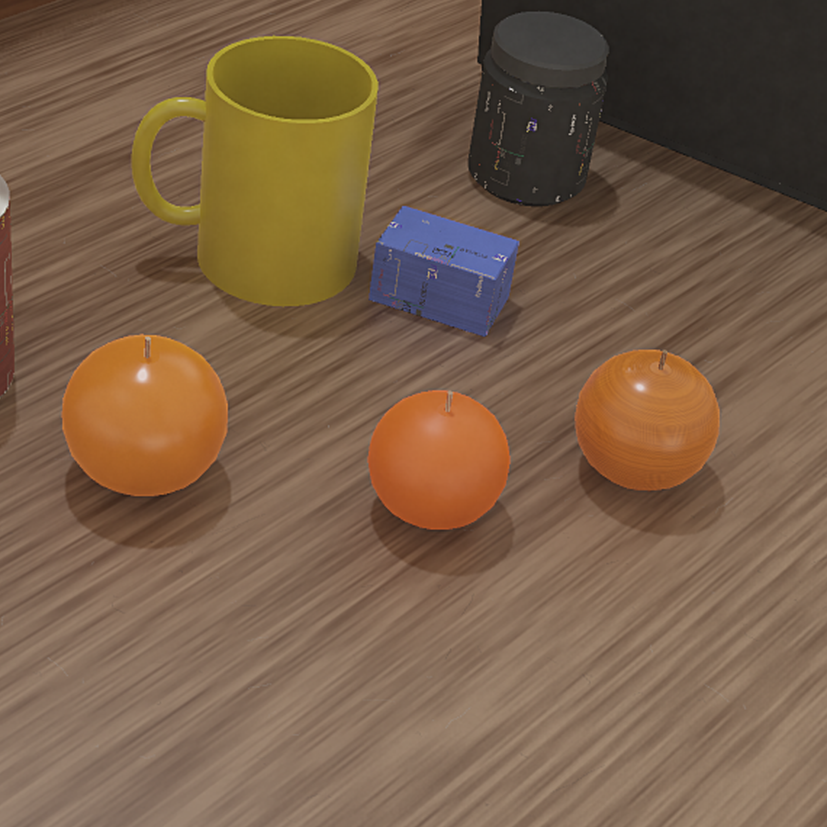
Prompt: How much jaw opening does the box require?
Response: 7.4 centimeters.

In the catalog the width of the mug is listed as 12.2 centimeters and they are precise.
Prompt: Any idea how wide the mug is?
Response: 12.2 centimeters.

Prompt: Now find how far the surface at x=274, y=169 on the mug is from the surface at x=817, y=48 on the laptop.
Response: 33.3 centimeters.

